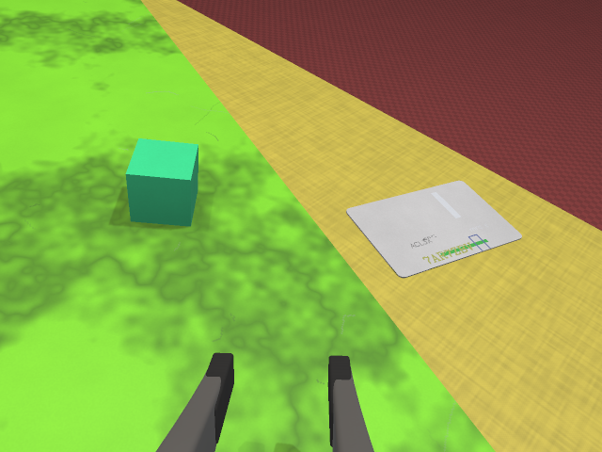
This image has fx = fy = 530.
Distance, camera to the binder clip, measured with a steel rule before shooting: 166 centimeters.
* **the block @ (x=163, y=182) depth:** 25 centimeters
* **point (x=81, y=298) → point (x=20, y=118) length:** 15 centimeters
